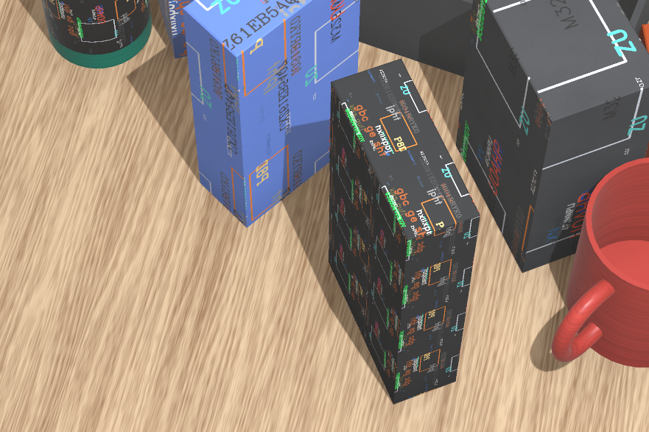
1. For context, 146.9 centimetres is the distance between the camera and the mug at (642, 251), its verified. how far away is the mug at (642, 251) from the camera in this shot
146.9 centimetres
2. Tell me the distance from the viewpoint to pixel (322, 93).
141.7 centimetres
